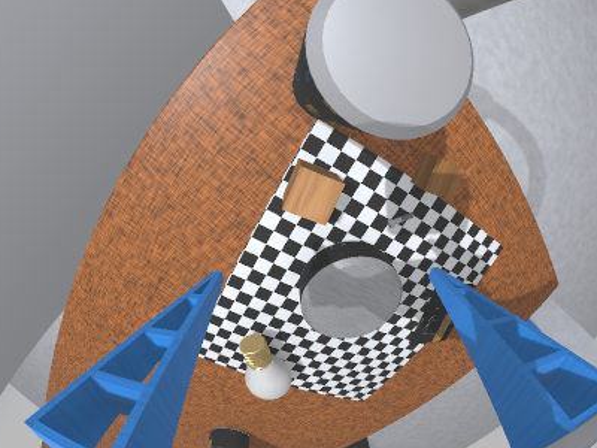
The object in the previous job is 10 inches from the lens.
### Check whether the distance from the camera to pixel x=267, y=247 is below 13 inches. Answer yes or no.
Yes

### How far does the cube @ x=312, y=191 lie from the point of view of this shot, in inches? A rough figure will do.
About 7 inches

